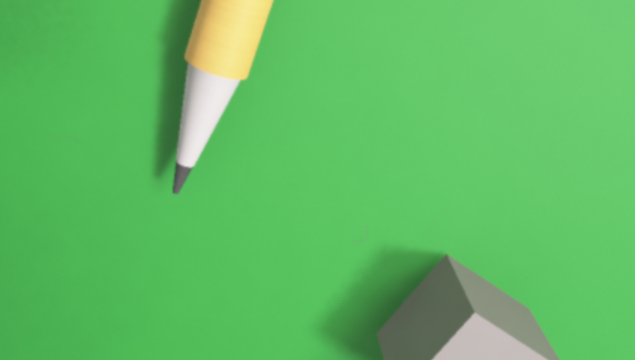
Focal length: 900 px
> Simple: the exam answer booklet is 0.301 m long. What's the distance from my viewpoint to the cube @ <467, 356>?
~0.239 m
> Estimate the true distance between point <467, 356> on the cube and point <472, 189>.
~0.047 m
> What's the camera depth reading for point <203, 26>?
~0.218 m
